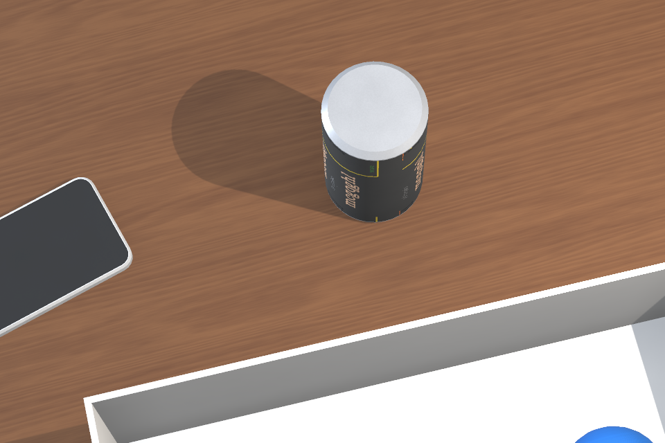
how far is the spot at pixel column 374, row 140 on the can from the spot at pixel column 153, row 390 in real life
7.9 inches

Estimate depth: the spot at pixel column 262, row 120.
46.7 inches

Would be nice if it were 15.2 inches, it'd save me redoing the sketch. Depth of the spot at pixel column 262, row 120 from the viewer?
46.7 inches

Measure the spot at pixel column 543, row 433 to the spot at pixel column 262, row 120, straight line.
11.3 inches

